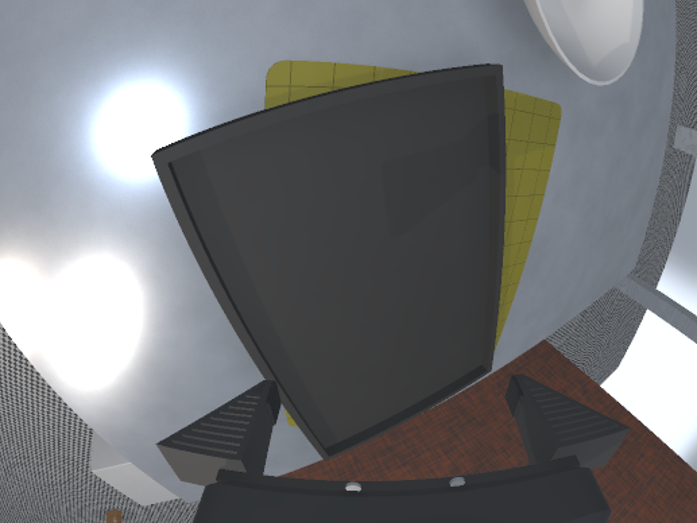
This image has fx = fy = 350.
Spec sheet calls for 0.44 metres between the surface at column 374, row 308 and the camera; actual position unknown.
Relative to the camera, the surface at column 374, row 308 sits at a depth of 0.244 metres.
